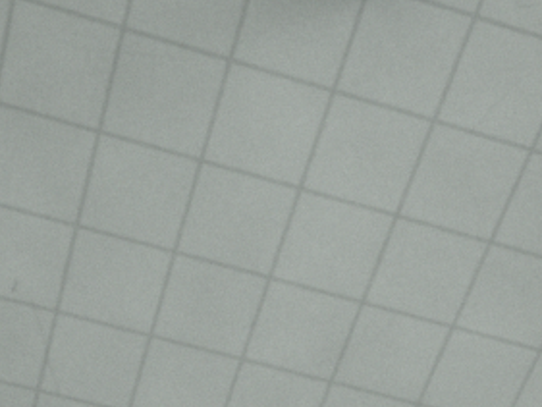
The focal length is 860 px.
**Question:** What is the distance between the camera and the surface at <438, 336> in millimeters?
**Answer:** 192 millimeters

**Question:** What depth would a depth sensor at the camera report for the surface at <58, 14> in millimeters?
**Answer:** 165 millimeters

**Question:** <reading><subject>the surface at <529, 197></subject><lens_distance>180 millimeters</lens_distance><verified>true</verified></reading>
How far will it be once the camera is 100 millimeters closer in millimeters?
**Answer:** 80 millimeters

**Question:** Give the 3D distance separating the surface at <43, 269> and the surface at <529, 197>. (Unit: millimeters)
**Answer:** 103 millimeters

